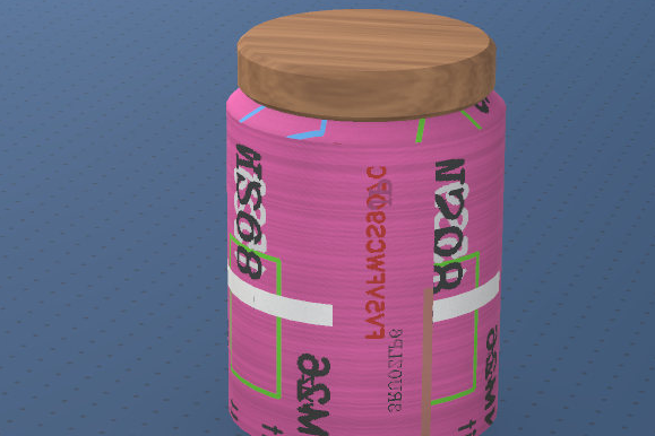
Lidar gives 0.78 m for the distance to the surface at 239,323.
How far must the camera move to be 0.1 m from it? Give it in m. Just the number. 0.68
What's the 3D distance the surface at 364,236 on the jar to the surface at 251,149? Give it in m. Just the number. 0.042
